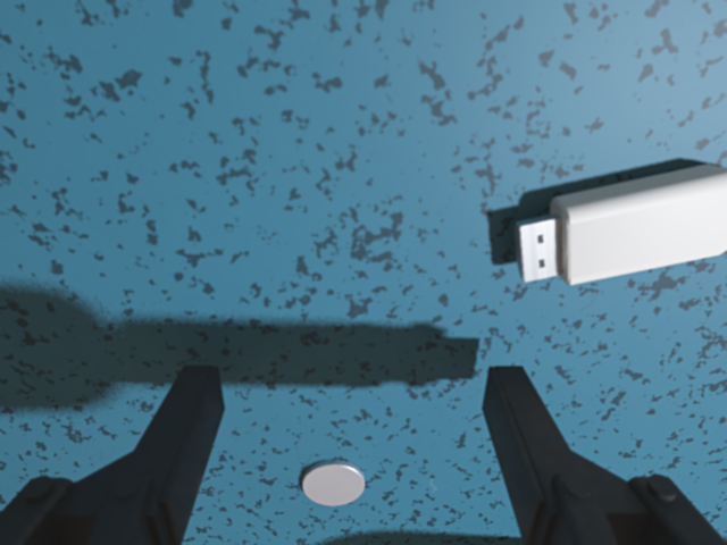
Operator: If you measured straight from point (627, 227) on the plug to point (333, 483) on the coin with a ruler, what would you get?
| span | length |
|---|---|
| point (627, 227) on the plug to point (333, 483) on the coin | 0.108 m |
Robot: 0.108 m.
